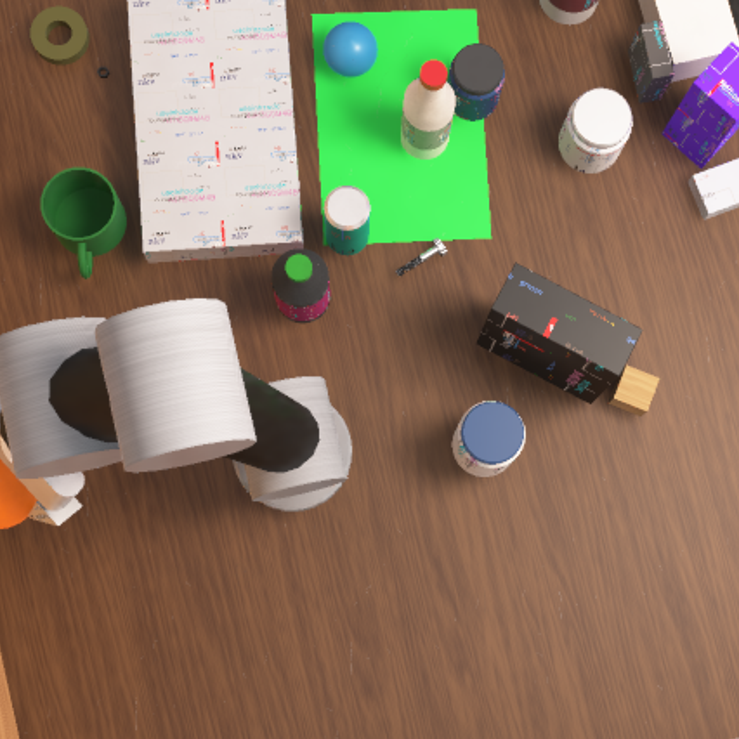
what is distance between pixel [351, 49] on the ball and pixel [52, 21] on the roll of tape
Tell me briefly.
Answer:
About 1.2 feet.
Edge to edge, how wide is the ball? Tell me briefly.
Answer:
Maybe 0.2 feet.
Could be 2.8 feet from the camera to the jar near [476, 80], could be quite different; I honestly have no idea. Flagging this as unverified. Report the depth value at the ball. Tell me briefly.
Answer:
Depth: 6.5 feet.
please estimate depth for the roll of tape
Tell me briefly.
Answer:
Approximately 6.5 feet.
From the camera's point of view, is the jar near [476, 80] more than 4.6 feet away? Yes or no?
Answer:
Yes
